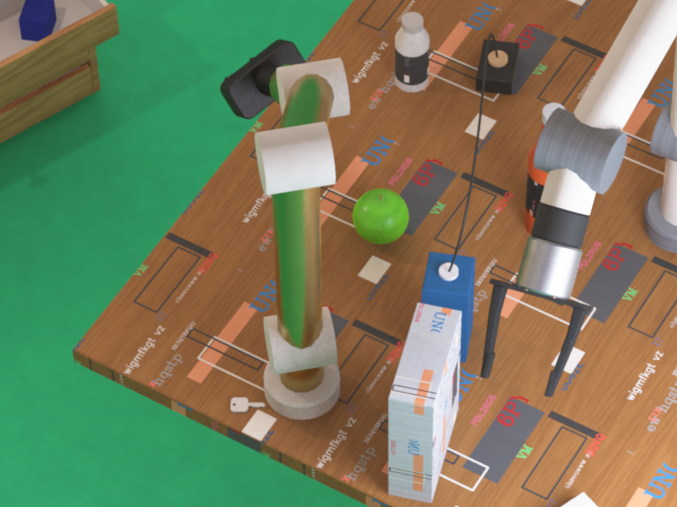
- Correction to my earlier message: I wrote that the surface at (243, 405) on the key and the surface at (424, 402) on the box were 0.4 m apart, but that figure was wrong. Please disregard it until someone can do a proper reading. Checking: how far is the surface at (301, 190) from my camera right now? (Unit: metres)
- 3.33 m
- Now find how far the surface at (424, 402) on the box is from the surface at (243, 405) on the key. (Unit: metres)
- 0.34 m
